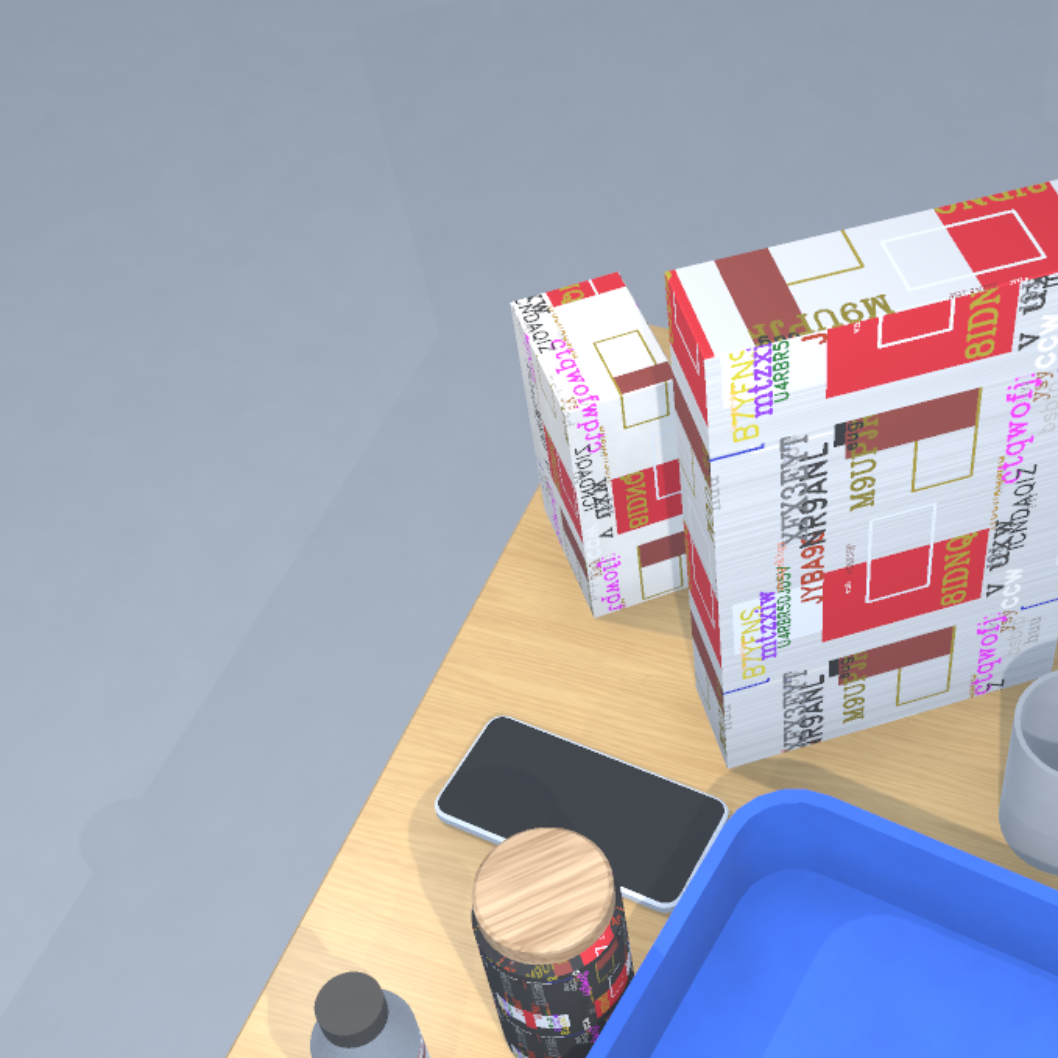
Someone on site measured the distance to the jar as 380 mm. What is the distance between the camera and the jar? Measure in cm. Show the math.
Distance from the camera = 38.0 cm (from the question)
No estimate is needed, so the answer is 38.0 cm.
